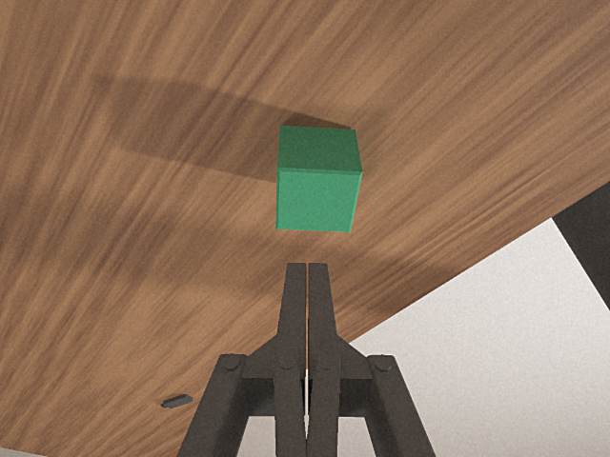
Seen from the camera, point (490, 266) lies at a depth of 1.58 m.
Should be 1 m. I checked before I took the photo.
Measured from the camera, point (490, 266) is 1 m away.
